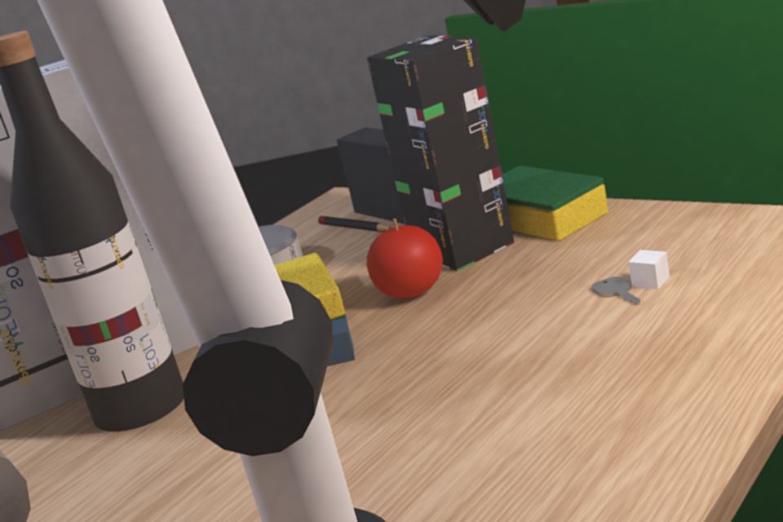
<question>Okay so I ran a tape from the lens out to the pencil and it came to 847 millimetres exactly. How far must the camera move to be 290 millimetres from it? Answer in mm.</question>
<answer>Going by the figure you gave, it's 557 millimetres.</answer>
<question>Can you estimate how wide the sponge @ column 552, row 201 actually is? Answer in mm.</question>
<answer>75 millimetres wide.</answer>
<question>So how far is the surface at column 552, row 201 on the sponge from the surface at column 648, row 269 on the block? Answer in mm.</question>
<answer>Straight line: 118 millimetres.</answer>
